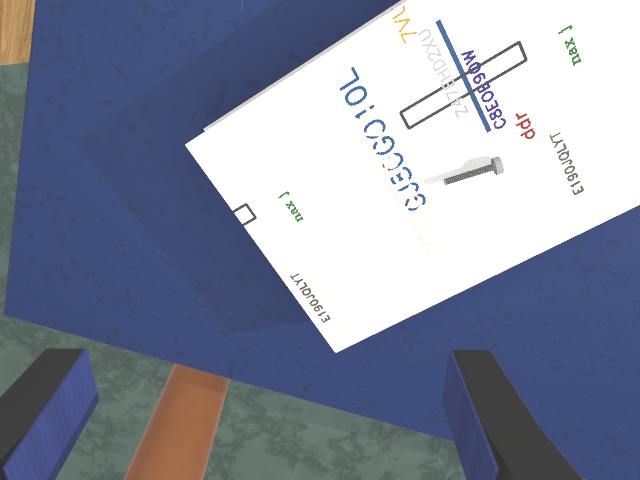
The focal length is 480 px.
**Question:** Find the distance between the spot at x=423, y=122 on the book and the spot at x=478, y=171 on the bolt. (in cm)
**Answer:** 3.1 cm

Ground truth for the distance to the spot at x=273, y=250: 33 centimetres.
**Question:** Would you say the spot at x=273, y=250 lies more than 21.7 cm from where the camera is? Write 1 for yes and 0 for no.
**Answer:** 1

